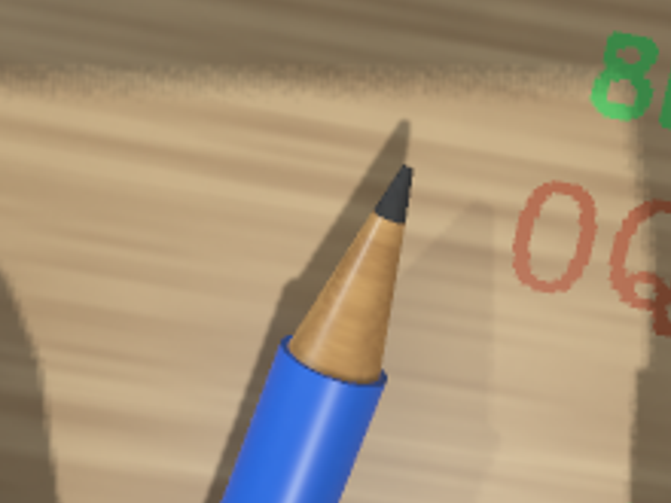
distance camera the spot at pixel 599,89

The spot at pixel 599,89 sits about 12.9 cm away.

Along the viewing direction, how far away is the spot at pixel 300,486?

Around 12.9 cm.

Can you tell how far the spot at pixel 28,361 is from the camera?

13.8 cm or so.

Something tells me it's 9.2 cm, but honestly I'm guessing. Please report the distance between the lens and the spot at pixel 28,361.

Roughly 13.8 cm from the viewpoint.

